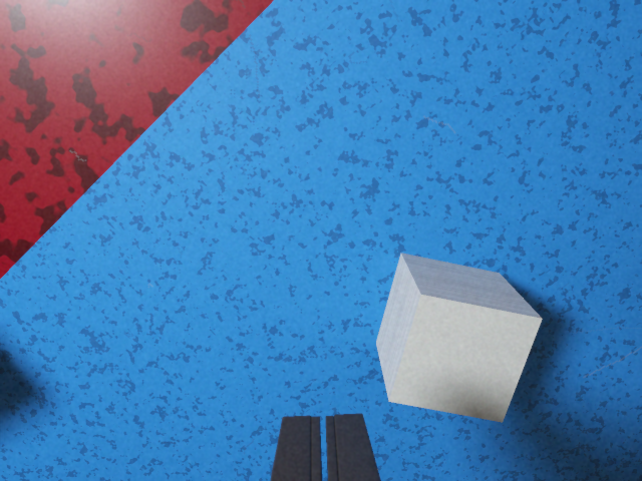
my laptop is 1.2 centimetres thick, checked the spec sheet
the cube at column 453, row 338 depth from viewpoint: 15 centimetres
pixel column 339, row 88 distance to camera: 16 centimetres
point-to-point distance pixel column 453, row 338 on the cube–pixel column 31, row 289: 15 centimetres
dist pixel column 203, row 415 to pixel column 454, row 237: 12 centimetres
